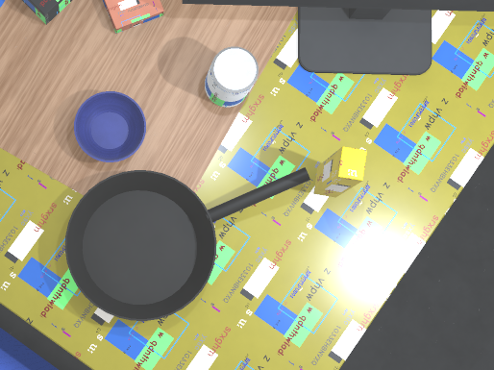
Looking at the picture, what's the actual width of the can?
approx. 0.07 m

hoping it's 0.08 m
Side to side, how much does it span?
approx. 0.07 m

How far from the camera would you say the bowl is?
approx. 1.8 m

